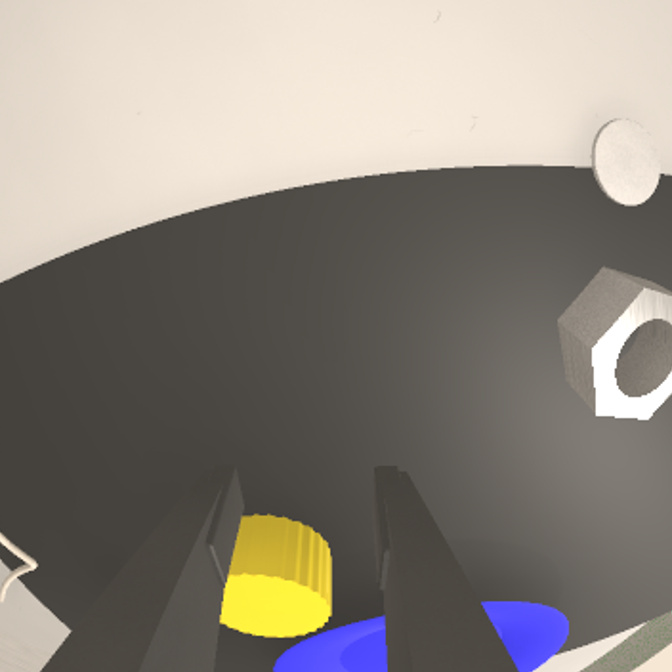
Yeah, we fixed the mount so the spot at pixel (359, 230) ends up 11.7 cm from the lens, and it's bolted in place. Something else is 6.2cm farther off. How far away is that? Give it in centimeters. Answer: 17.9cm
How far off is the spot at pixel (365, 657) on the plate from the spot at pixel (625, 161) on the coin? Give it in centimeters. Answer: around 30.6cm
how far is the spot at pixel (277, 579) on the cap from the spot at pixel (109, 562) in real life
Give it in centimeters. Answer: around 12.2cm
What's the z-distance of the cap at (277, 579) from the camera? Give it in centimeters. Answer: around 13.3cm
